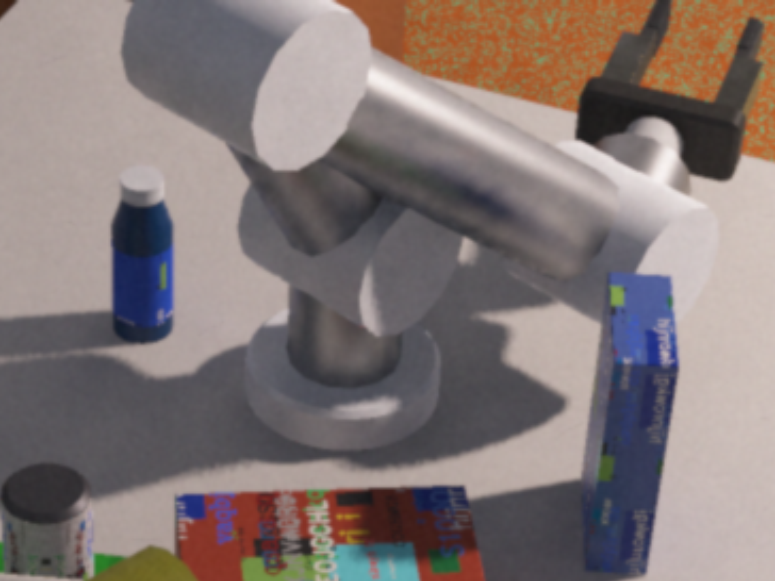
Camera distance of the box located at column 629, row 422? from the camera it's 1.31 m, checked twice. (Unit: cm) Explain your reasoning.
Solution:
Depth ≈ 131.0 cm (given)
There's nothing to calculate: the depth is 131.0 cm.
